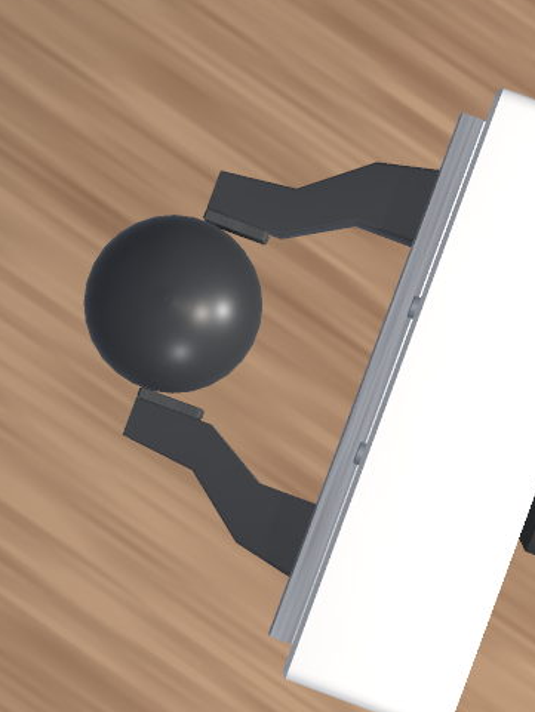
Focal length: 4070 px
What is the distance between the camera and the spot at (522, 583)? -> 47.2 in.
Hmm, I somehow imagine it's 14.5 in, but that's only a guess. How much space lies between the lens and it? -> 47.2 in.
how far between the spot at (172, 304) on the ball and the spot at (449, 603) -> 3.5 in.
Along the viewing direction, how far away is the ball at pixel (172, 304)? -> 35 in.
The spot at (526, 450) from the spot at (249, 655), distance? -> 12.9 in.
